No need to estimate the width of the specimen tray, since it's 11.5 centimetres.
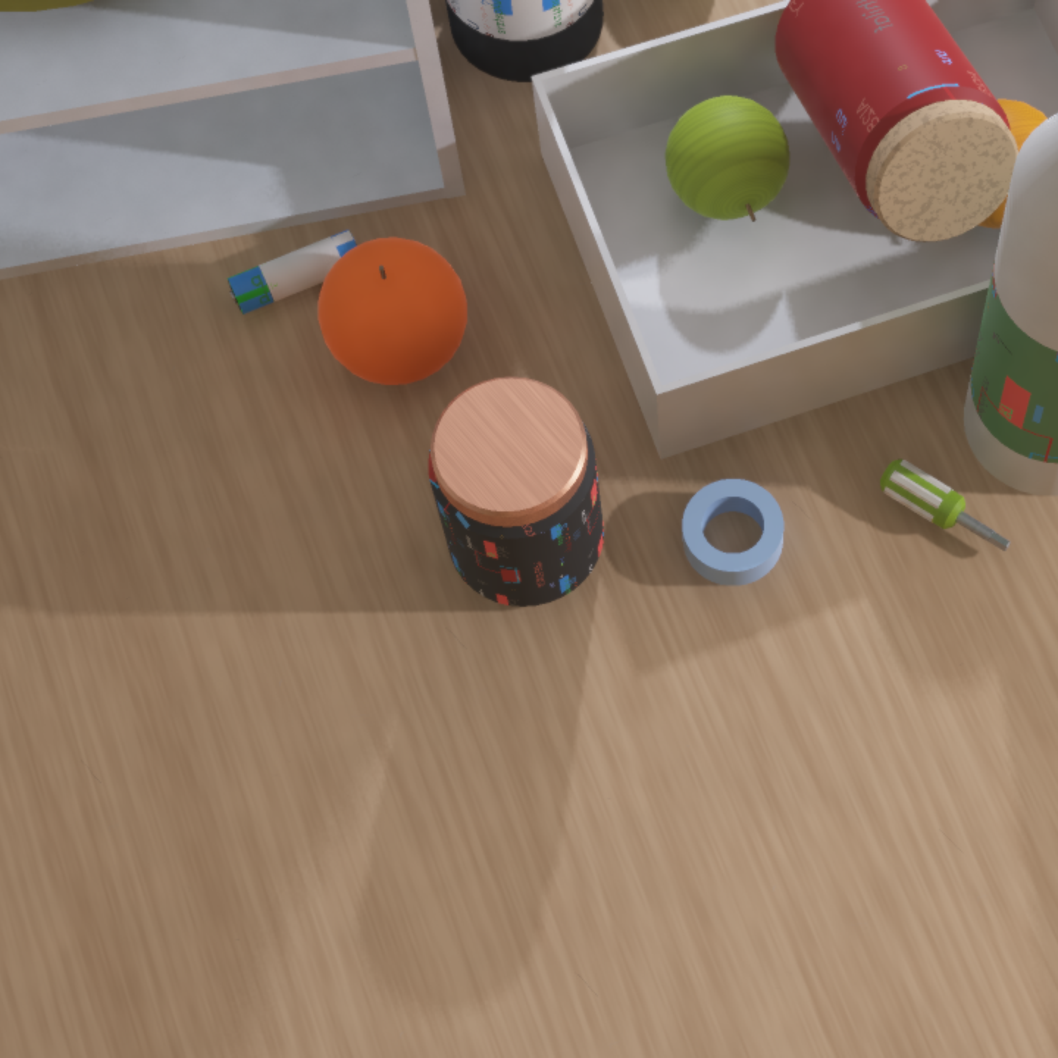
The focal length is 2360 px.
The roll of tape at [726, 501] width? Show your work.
Distance from the camera ≈ 120.0 cm
Endpoints: (684, 532), (782, 532)
Apparent size = 782 - 684 = 98 px
Real size = distance from the camera · apparent size / focal length = 120.0 · 98 / 2360 = 5.0 cm
